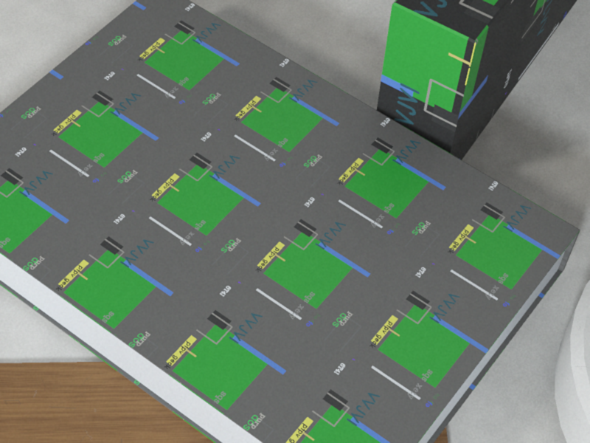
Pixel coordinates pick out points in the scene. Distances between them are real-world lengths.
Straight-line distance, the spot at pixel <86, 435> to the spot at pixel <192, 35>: 18.4 cm.
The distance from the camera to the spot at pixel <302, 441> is 42.2 cm.
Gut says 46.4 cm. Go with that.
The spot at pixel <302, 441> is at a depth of 42.2 cm.
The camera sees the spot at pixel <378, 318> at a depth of 45.2 cm.
